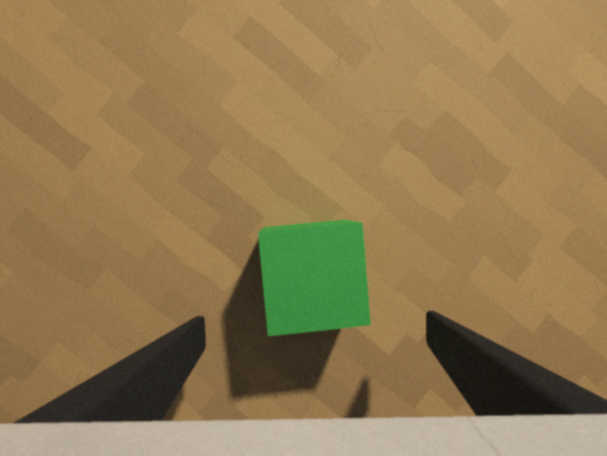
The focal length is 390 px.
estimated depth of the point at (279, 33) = 17.5 cm
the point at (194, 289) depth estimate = 17.9 cm
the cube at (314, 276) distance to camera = 14.2 cm
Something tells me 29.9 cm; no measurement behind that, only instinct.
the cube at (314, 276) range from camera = 14.2 cm
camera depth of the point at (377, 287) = 18.3 cm
